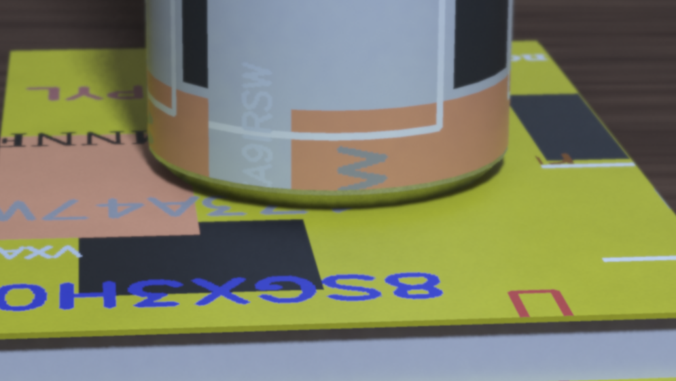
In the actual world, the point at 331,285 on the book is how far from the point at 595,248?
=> 0.05m.
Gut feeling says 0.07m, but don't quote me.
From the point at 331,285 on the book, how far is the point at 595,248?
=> 0.05m.
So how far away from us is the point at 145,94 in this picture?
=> 0.52m.
